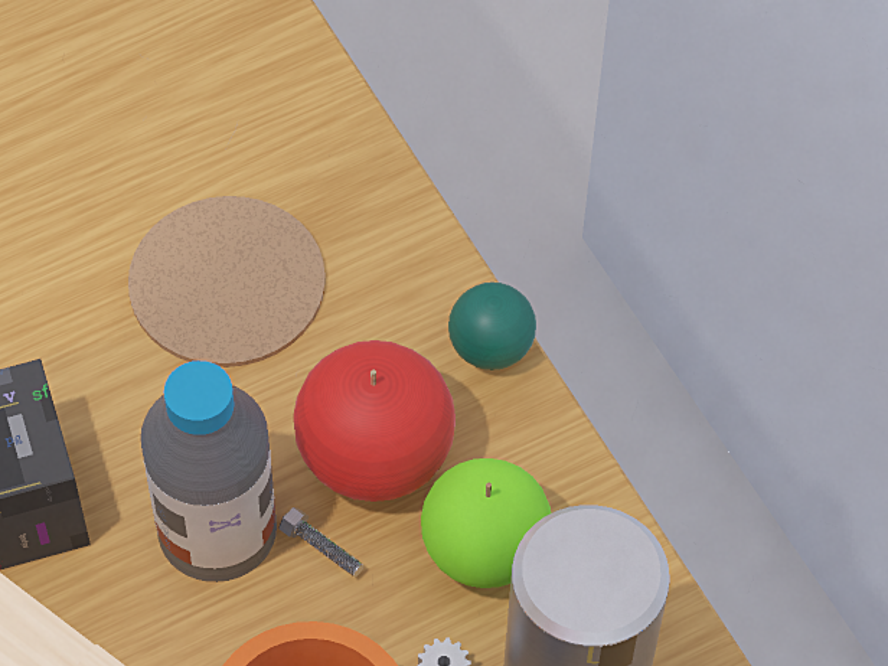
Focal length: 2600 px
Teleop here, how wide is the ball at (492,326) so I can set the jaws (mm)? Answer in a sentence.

The physical width of the ball at (492,326) comes out to 42 millimetres.

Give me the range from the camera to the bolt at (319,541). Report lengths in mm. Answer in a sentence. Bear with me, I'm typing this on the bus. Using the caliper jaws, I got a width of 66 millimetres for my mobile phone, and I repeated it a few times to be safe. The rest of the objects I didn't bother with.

The distance between the lens and the bolt at (319,541) is 1236 millimetres.

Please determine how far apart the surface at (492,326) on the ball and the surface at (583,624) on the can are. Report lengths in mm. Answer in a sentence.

As the crow flies, the surface at (492,326) on the ball to the surface at (583,624) on the can is 214 millimetres.

